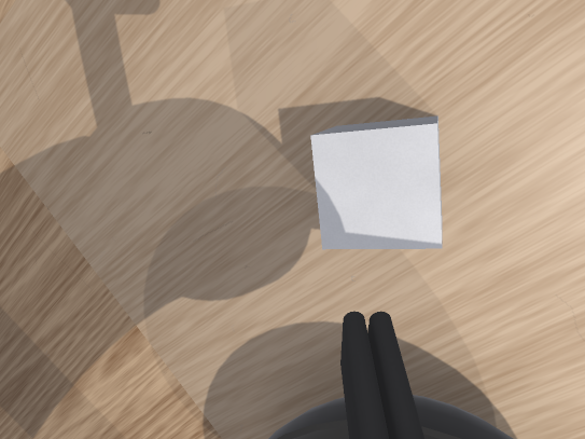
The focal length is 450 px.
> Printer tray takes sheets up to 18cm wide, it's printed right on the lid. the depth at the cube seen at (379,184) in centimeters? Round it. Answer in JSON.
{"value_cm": 17}
